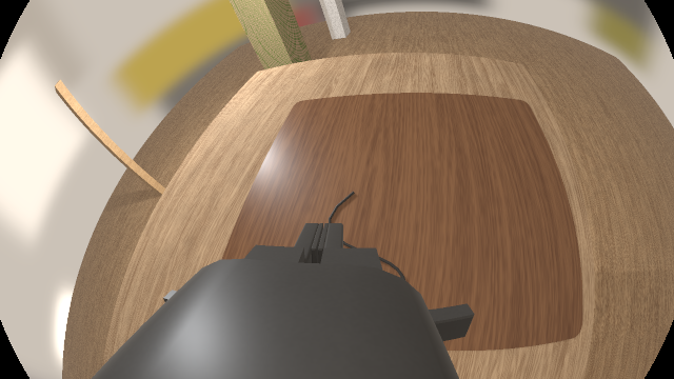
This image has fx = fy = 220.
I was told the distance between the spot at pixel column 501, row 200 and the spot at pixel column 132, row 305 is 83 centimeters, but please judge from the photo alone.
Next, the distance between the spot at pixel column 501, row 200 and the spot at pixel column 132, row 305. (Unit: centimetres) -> 60.2 centimeters
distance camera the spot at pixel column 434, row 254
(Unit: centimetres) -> 19.9 centimeters
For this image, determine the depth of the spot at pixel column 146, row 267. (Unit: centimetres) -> 29 centimeters
